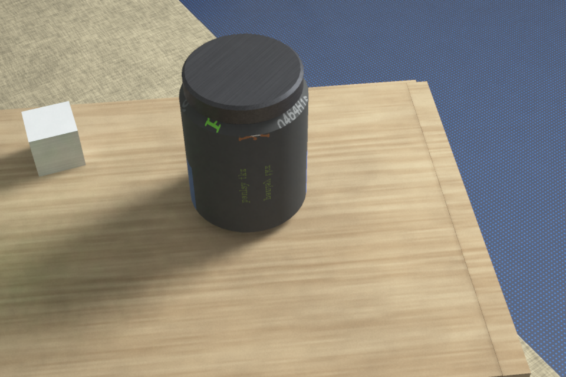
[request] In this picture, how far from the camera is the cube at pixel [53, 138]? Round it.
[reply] Roughly 61 cm.
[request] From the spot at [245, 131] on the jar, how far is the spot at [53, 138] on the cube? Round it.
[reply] Roughly 17 cm.
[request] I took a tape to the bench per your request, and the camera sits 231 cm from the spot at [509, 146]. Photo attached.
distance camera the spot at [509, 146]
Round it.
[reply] 231 cm.
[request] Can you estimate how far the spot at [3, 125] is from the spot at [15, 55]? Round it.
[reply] Roughly 61 cm.
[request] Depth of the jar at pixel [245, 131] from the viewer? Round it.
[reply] Roughly 52 cm.
